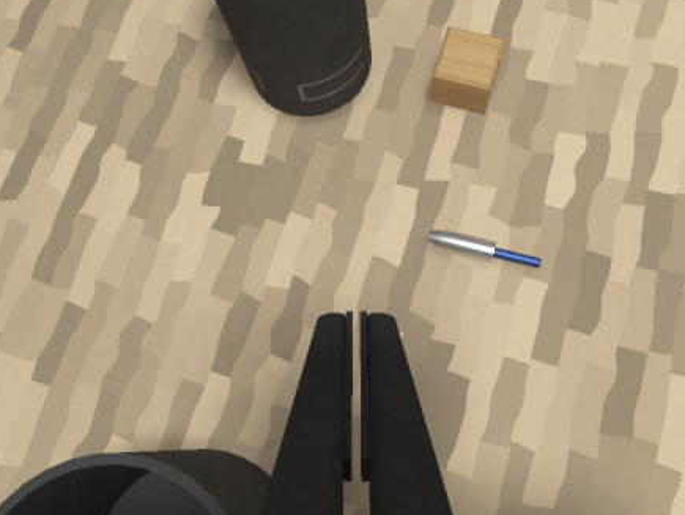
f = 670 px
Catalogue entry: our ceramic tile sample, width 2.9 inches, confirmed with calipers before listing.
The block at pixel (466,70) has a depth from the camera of 10.1 inches.
